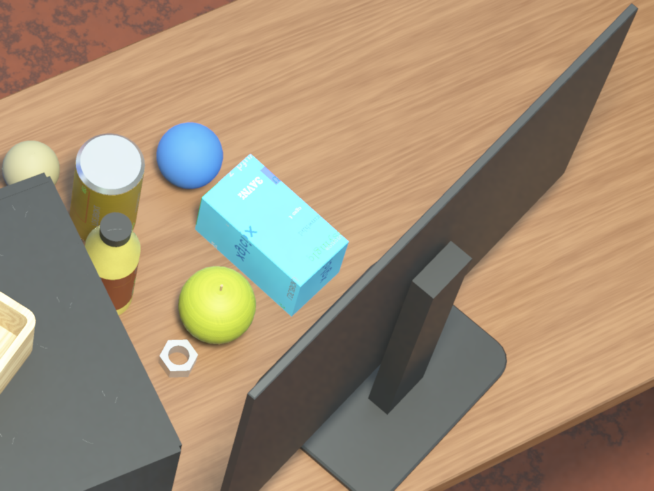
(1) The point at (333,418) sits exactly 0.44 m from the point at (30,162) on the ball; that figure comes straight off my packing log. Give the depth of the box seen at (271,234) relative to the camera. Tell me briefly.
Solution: The camera is 3.19 m from the box seen at (271,234).
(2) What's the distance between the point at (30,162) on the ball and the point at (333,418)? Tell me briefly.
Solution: Based on your figure, 0.44 m.
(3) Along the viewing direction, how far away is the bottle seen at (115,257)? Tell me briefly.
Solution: 3.09 m from the camera.
